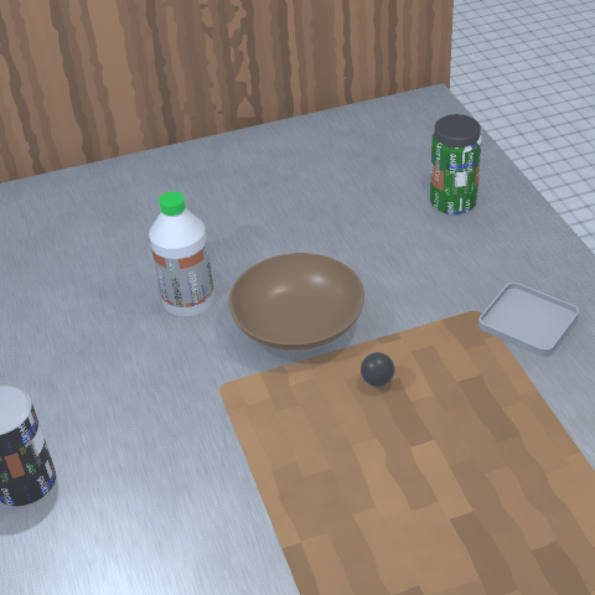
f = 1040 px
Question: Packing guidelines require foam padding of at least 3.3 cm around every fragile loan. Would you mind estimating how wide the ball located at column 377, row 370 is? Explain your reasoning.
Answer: Distance ≈ 118.3 cm
Opposite edges: (361, 369), (394, 369)
Size in the image = 394 - 361 = 33 px
Real size = distance * size in the image / focal length = 118.3 * 33 / 1040 = 3.8 cm
